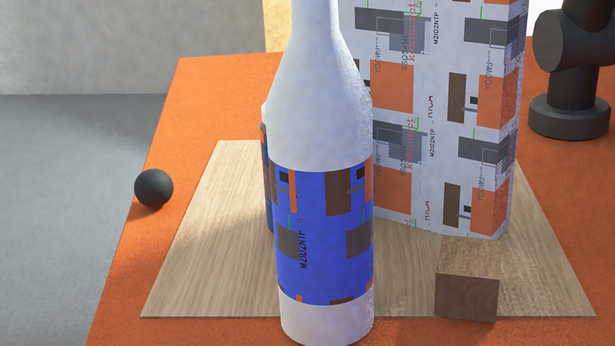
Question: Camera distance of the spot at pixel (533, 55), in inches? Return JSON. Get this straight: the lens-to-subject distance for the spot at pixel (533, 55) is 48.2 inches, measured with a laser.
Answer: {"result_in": 48.2}

